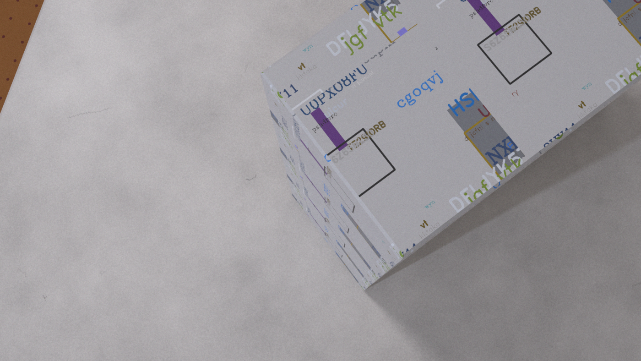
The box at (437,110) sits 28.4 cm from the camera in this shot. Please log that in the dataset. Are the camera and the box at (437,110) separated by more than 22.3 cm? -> yep
